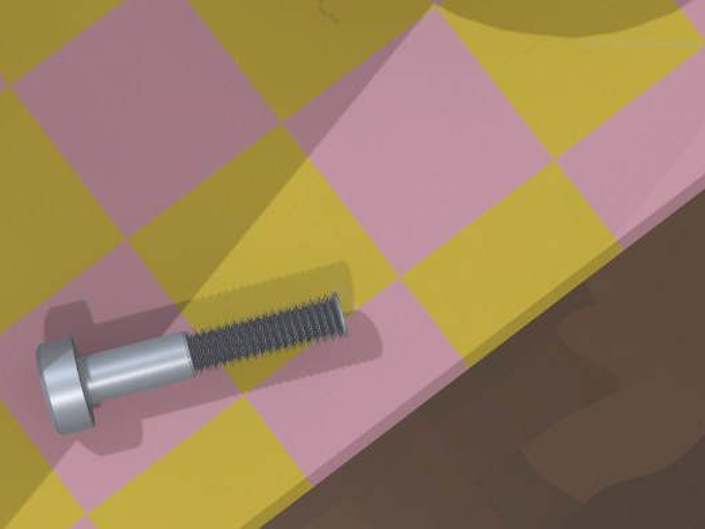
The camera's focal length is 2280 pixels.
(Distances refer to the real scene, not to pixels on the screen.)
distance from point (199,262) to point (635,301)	66.2 centimeters
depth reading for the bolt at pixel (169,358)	36.2 centimeters
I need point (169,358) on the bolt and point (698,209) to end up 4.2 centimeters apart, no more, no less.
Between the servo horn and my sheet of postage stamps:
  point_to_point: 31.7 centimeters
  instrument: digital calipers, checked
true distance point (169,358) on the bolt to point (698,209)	68.8 centimeters
